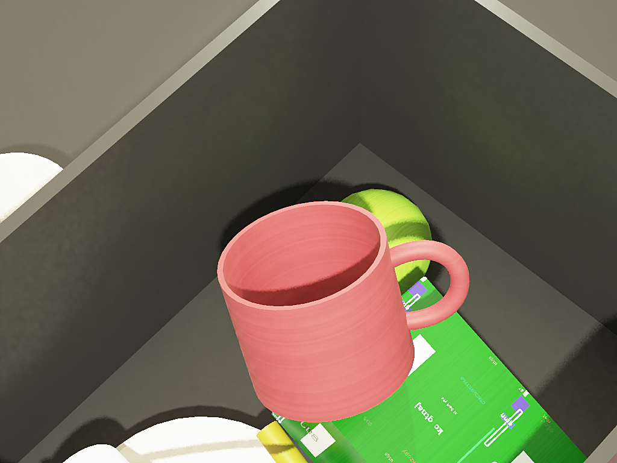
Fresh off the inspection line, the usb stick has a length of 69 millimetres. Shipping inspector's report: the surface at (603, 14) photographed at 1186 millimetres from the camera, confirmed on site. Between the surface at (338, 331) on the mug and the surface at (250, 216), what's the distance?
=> 229 millimetres
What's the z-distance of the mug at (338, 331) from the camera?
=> 849 millimetres
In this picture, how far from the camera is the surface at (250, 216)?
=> 1064 millimetres
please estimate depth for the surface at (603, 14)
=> 1186 millimetres
